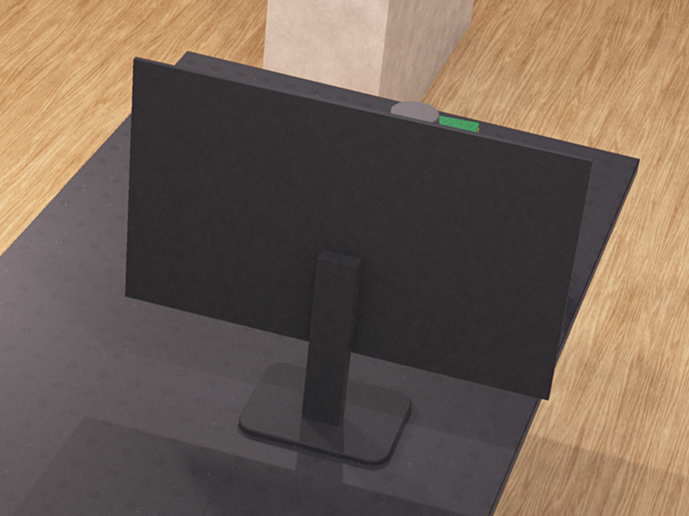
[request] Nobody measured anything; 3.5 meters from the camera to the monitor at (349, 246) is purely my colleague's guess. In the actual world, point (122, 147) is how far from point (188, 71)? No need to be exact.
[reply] 0.8 meters
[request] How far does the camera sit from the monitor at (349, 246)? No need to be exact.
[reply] 2.7 meters
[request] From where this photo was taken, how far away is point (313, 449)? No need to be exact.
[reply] 2.8 meters
